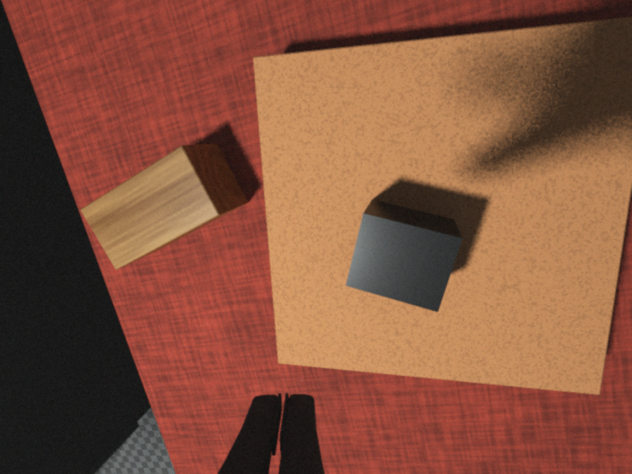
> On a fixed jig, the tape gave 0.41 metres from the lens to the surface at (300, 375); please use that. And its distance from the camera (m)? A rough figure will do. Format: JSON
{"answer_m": 0.41}
